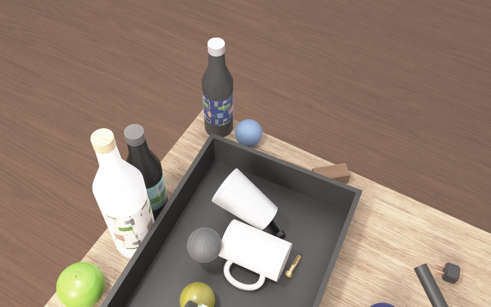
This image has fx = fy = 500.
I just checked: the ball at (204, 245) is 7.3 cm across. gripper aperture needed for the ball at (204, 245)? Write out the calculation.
Real span = 7.3 cm (your figure)
Answer: 7.3 cm
